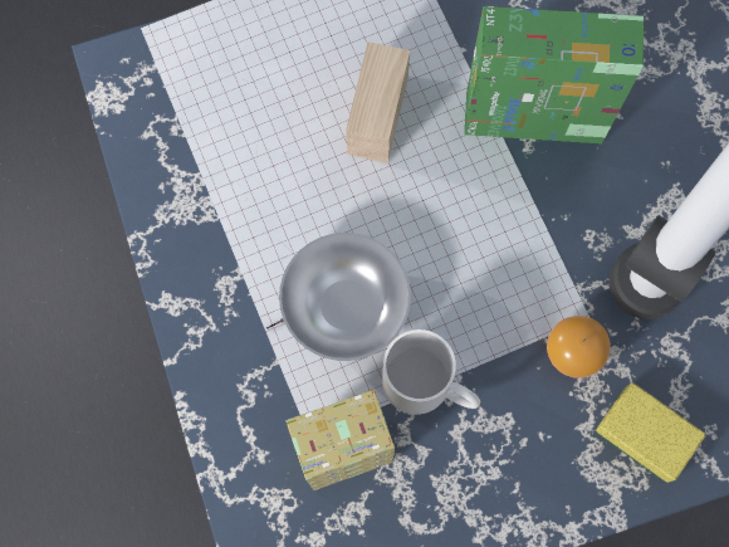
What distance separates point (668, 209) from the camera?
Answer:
53.7 inches
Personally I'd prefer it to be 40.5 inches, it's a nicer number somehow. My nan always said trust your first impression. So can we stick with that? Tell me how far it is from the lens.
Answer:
53.7 inches
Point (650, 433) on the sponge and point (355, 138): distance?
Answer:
18 inches
